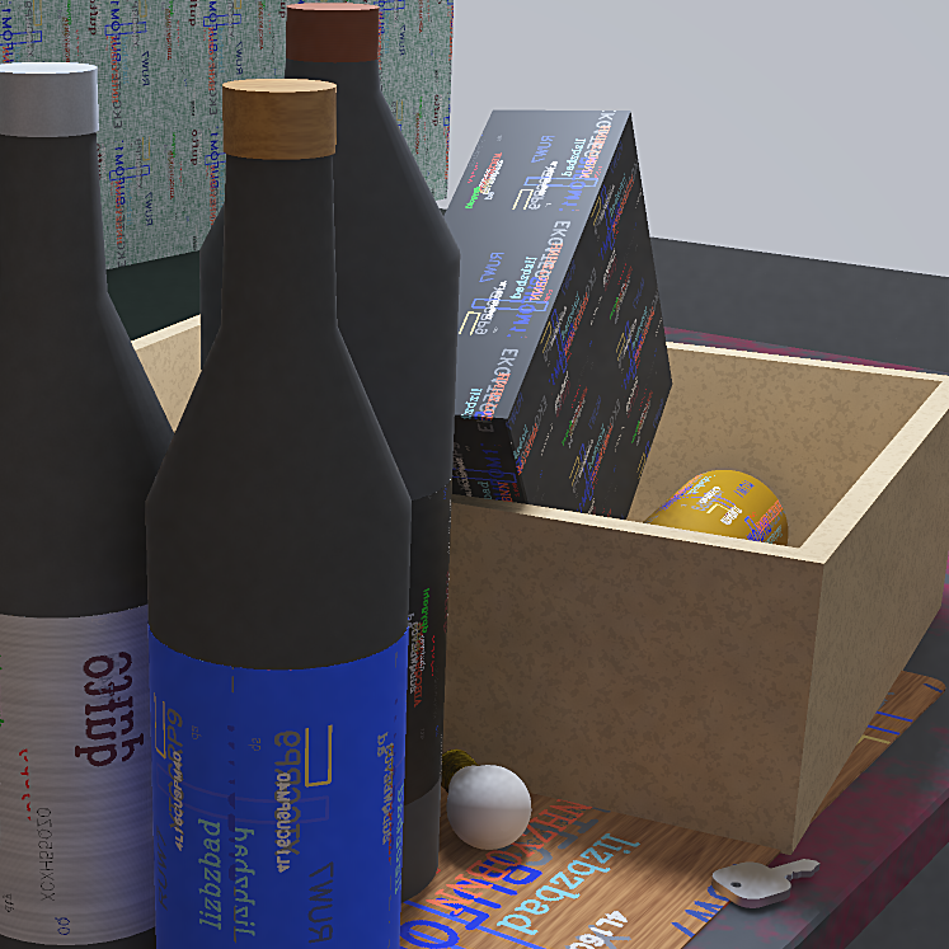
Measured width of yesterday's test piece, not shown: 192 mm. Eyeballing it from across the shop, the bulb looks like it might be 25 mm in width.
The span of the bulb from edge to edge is 31 mm.
